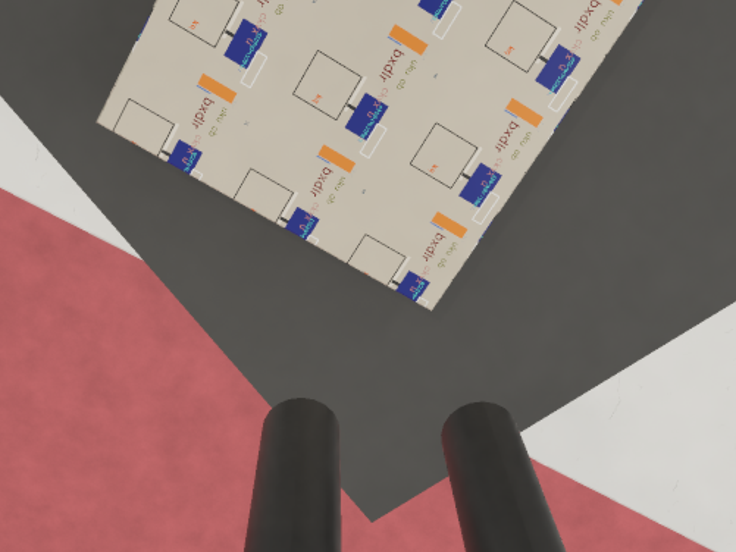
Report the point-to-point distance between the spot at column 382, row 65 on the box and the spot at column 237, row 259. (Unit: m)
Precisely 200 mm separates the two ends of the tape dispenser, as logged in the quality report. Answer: 0.142 metres.
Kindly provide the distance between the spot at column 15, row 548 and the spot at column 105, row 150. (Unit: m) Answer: 1.446 metres.
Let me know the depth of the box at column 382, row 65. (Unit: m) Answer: 0.349 metres.
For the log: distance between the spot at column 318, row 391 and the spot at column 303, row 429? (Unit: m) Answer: 0.363 metres.
